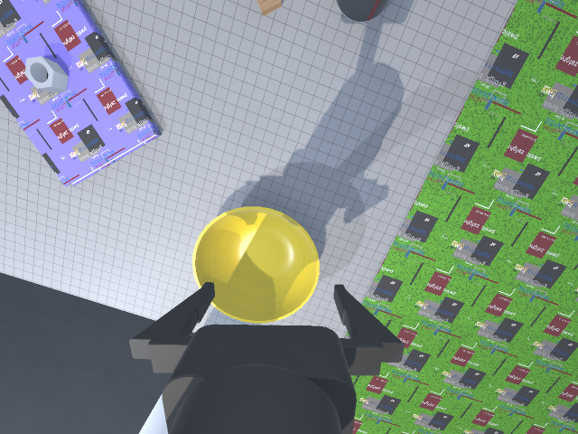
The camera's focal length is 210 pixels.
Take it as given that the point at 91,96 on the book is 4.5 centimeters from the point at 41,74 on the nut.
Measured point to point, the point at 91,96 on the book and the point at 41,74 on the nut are 4.5 centimeters apart.
